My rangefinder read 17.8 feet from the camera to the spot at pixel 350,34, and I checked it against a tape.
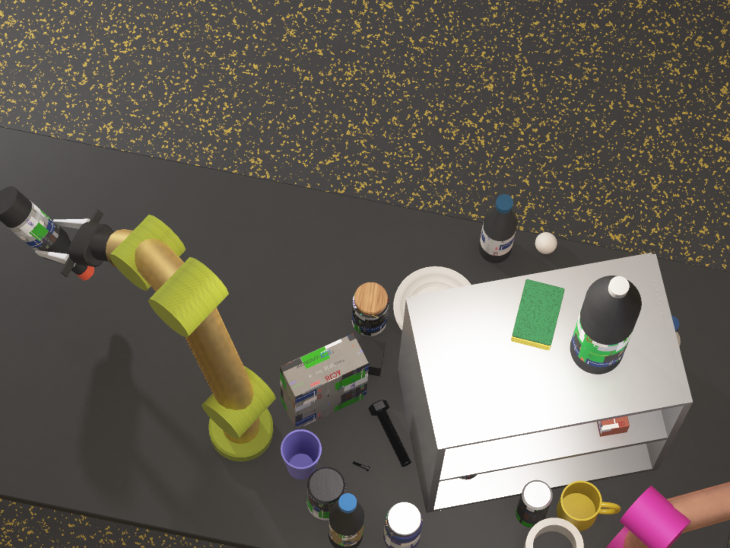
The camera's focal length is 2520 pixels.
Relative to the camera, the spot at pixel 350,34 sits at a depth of 17.8 feet.
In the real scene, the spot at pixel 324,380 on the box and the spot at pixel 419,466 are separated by 0.8 feet, point to point.
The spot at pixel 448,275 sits 15 feet from the camera.
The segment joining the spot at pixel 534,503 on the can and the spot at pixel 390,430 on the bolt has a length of 1 foot.
